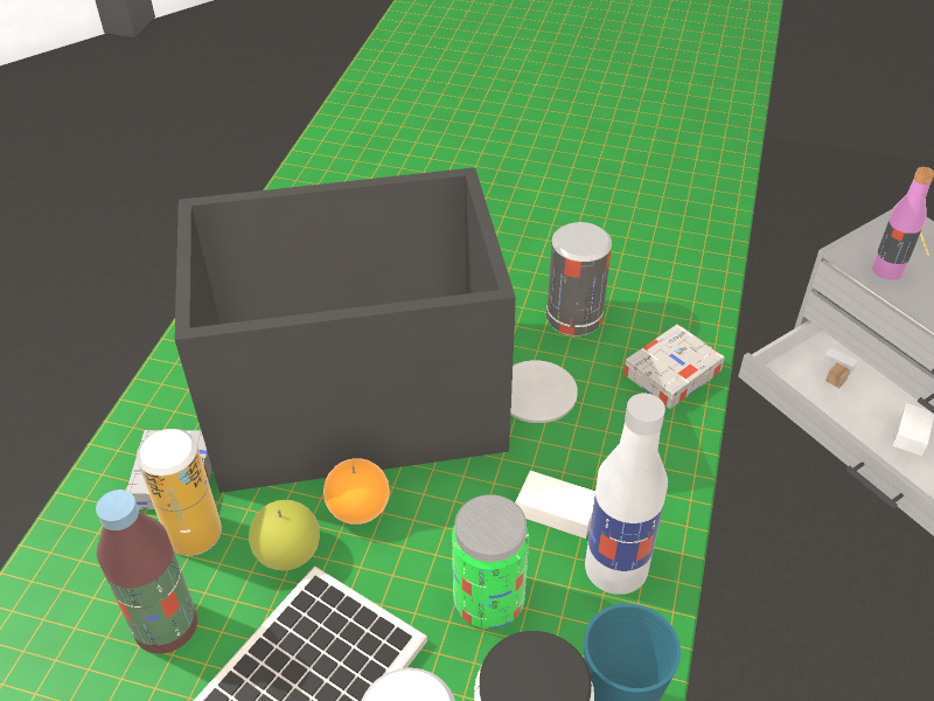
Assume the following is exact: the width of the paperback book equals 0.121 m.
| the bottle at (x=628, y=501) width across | 0.058 m |
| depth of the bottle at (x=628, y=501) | 0.859 m |
